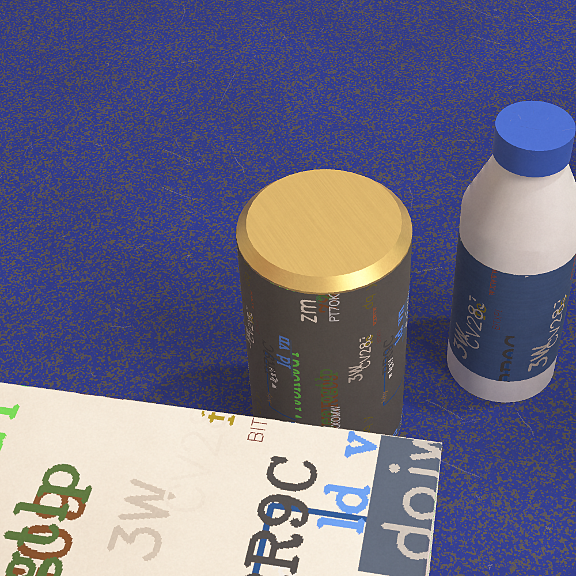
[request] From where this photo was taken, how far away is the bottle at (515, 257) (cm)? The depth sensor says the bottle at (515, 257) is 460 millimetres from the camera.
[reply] The distance from the camera to the bottle at (515, 257) is 46 cm.
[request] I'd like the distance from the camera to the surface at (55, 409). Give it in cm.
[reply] The camera is separated from the surface at (55, 409) by 32.9 cm.
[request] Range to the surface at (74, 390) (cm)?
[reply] The surface at (74, 390) is at a depth of 54 cm.
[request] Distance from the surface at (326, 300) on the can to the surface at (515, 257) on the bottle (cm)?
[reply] The segment joining the surface at (515, 257) on the bottle and the surface at (326, 300) on the can has a length of 8.8 cm.
